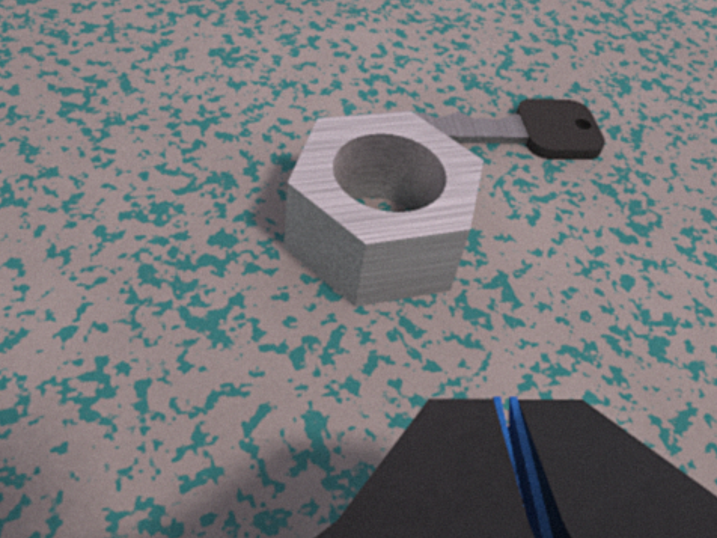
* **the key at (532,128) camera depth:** 170 millimetres
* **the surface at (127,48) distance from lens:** 176 millimetres
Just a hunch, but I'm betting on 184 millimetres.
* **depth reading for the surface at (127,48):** 176 millimetres
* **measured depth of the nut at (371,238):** 123 millimetres
